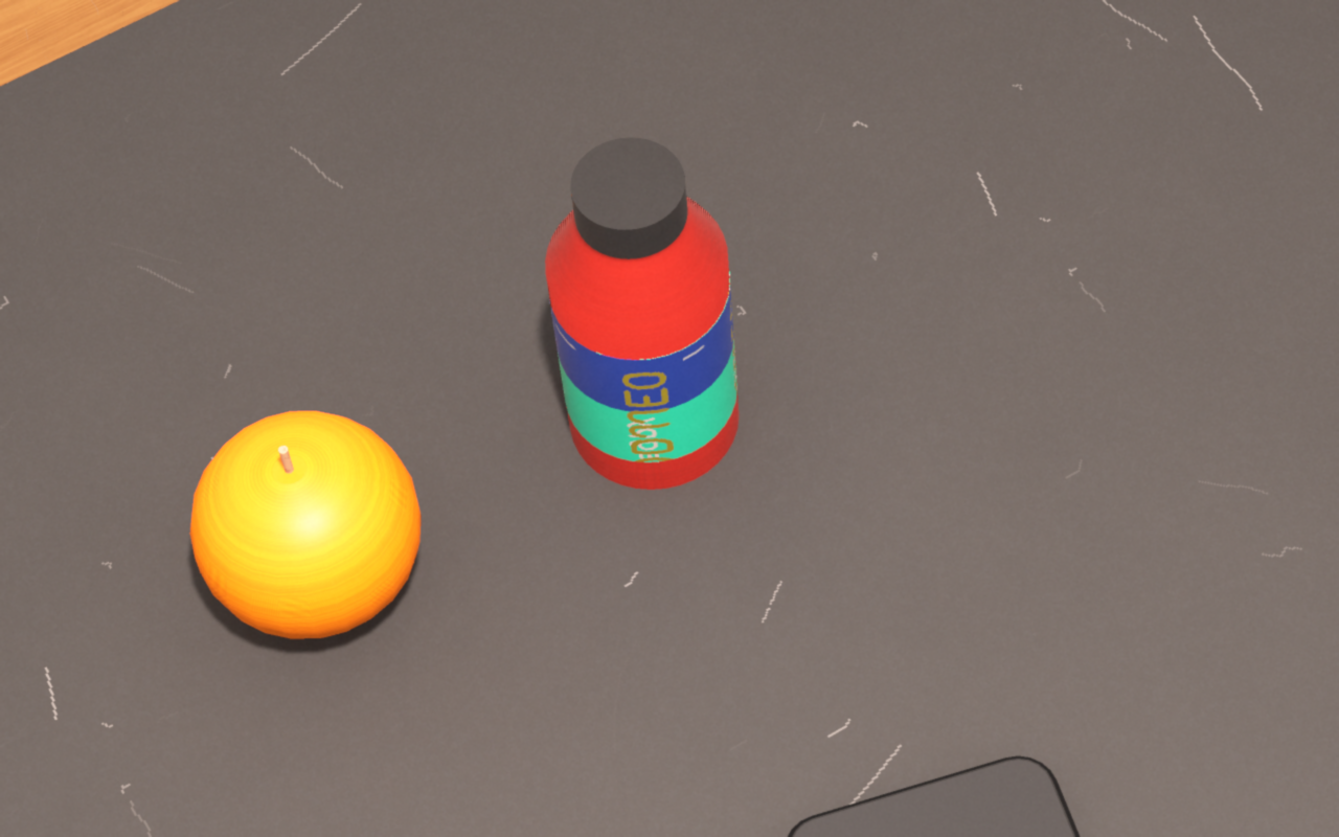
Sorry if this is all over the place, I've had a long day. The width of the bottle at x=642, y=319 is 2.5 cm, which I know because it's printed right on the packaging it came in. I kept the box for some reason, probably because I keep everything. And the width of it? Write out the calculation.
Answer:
Physical span ≈ 2.5 cm, as given
Answer: 2.5 cm
